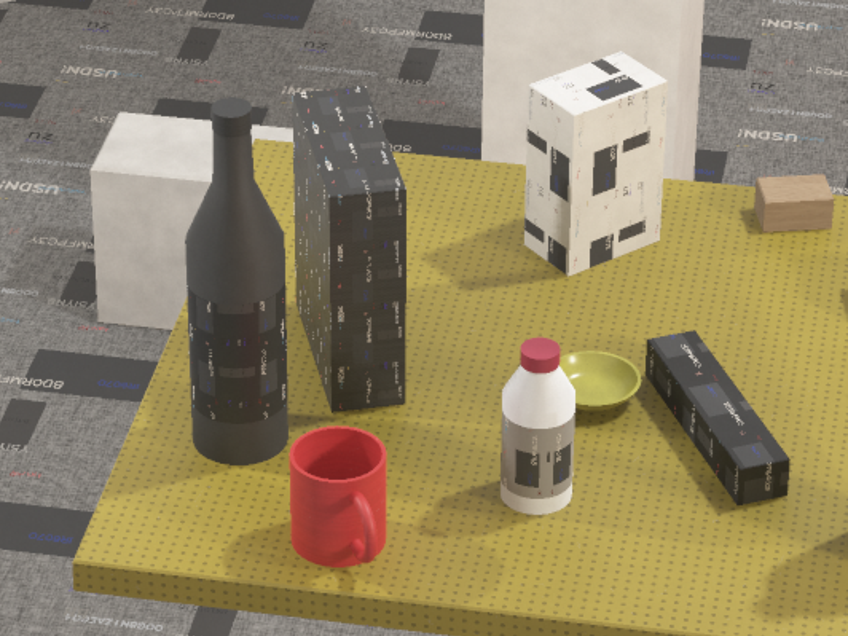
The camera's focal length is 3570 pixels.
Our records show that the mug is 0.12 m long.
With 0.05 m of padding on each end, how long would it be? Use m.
0.22

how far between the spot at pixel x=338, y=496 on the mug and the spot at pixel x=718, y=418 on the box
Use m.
0.37

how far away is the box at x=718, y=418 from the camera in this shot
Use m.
3.12

